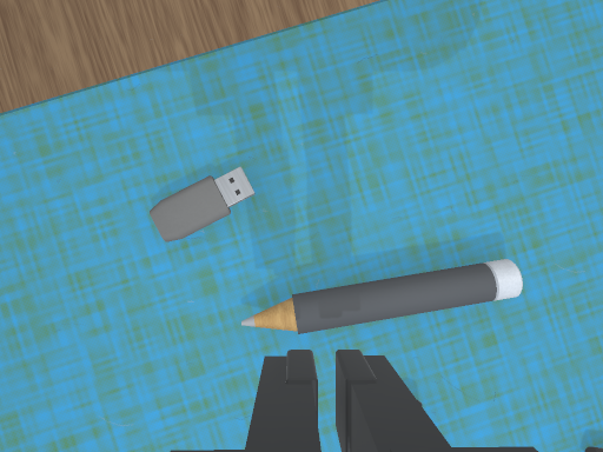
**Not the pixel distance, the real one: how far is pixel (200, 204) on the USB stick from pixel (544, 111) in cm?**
14.9 cm

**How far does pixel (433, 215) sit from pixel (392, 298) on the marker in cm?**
4.1 cm

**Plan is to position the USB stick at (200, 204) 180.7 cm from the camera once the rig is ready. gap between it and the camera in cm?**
15.7 cm

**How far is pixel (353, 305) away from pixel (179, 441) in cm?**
9 cm

